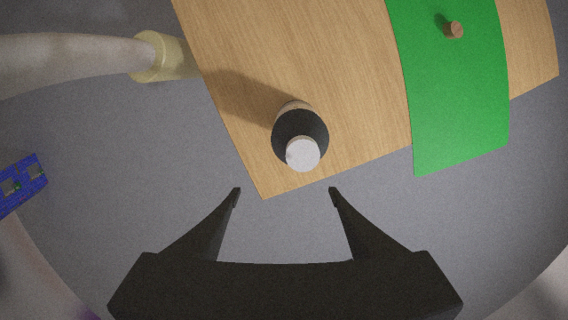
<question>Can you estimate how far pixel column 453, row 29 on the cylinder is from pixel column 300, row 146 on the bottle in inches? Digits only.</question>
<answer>13.4</answer>
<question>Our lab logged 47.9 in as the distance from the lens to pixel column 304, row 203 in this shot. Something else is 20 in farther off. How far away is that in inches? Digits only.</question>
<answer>67.9</answer>
